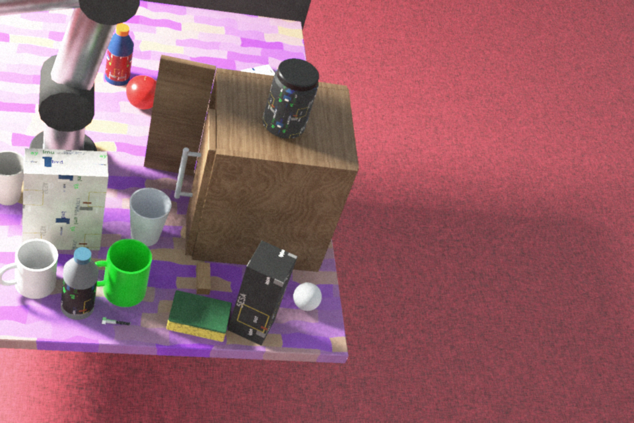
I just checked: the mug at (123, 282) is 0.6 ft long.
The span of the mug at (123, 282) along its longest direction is 0.6 ft.
